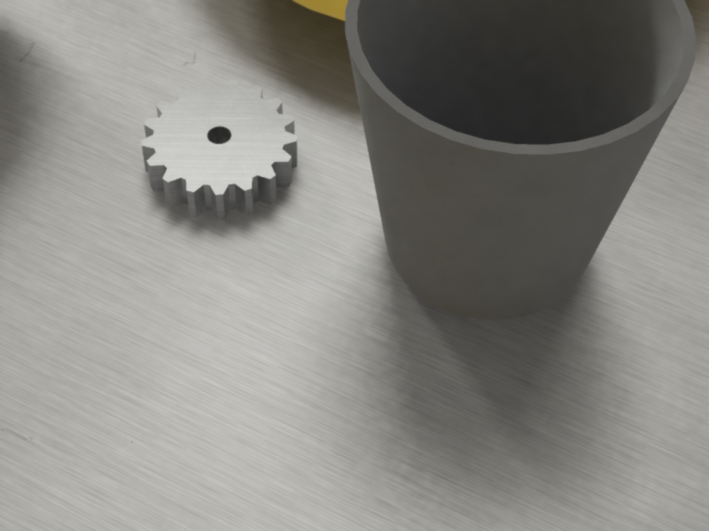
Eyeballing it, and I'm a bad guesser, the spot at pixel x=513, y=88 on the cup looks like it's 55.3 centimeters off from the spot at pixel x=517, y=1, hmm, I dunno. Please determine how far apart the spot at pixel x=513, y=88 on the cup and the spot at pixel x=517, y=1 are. About 3 centimeters
